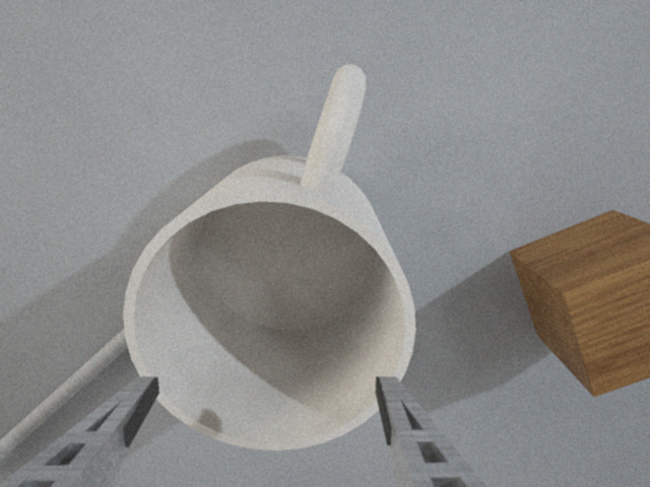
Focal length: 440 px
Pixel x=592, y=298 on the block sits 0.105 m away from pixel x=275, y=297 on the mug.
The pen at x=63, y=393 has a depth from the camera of 0.177 m.
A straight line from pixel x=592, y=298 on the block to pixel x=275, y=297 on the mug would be 0.105 m long.
